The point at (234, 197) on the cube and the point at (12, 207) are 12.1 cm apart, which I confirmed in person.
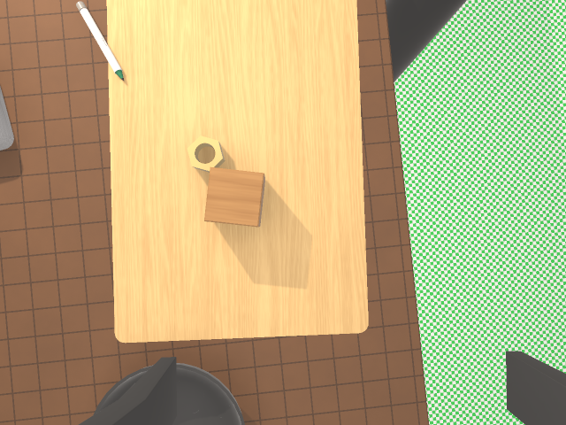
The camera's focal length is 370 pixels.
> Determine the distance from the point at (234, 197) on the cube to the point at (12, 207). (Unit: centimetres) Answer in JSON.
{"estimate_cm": 12.1}
